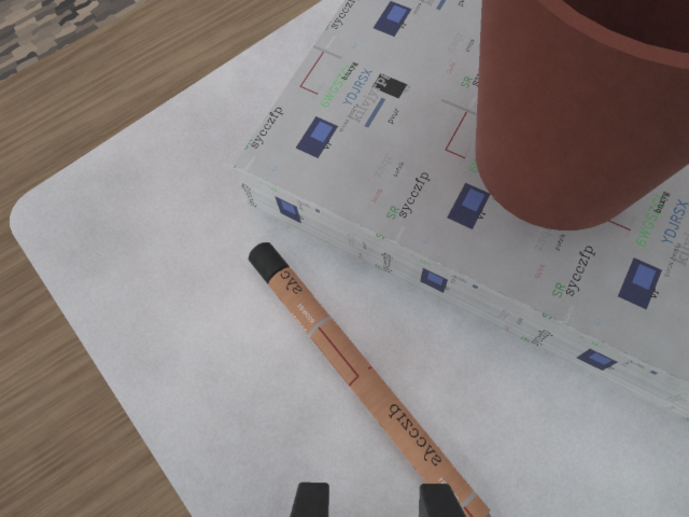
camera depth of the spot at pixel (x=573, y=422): 186 millimetres
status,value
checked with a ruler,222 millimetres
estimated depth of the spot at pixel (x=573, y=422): 222 millimetres
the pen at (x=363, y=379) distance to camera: 220 millimetres
